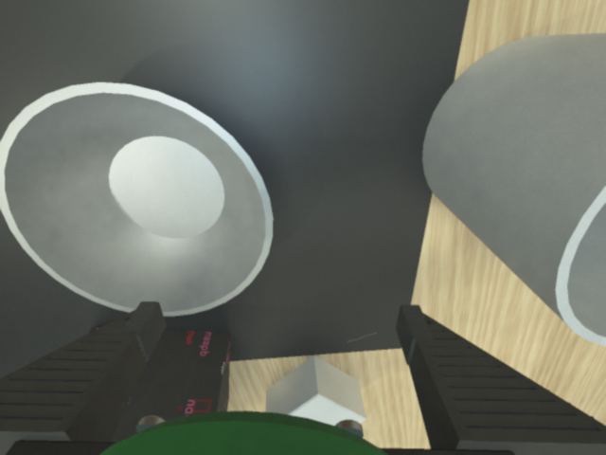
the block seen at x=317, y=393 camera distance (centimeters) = 20.1
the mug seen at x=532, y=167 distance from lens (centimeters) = 8.8
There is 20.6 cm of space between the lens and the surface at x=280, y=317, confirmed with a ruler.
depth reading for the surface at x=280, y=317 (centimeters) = 20.6
